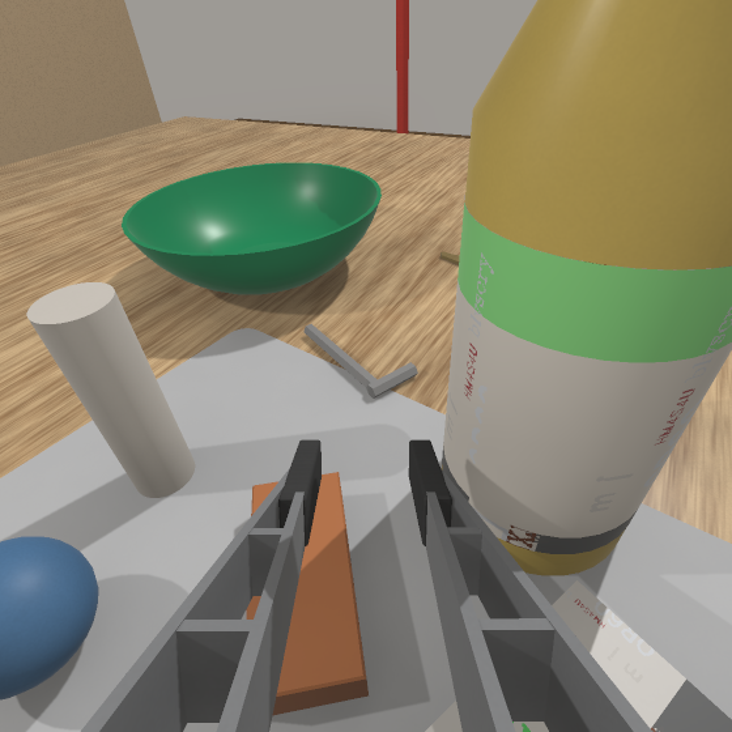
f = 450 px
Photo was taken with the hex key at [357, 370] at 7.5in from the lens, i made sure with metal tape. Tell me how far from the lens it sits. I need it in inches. 7.5in
